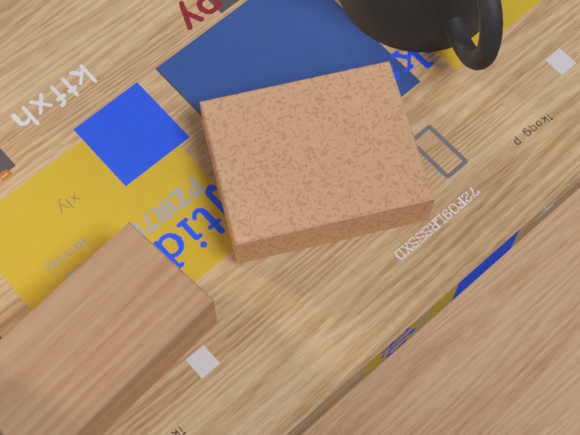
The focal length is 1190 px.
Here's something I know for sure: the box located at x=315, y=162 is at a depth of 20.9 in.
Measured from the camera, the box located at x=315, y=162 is 20.9 in away.
